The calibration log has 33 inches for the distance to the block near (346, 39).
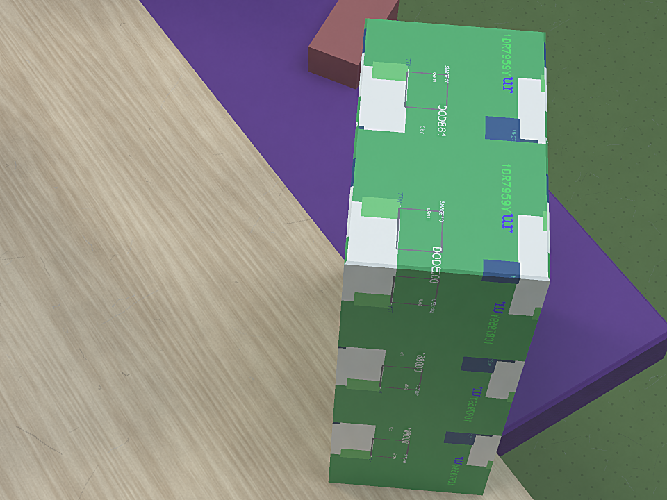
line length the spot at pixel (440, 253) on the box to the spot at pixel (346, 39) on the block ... 14 inches
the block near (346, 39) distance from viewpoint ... 33 inches
